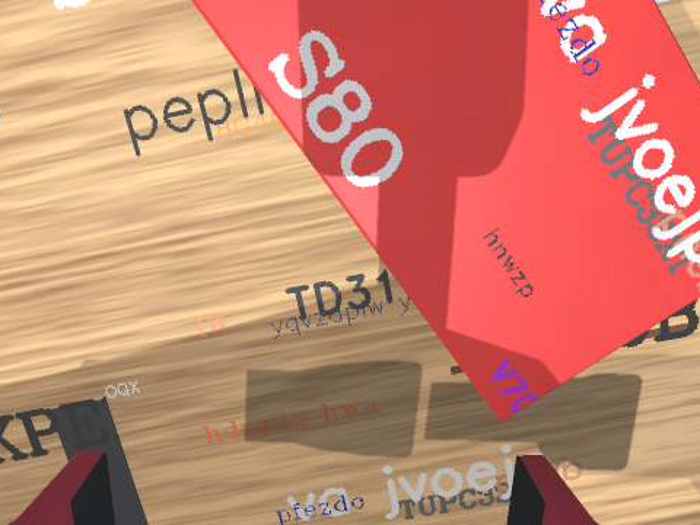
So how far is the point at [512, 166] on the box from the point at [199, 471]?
About 127 mm apart.
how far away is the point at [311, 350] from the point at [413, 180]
Estimated: 65 mm.
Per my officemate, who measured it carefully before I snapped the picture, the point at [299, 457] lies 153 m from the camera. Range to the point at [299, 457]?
About 153 mm, going by the photo. Is 153 m a typo?
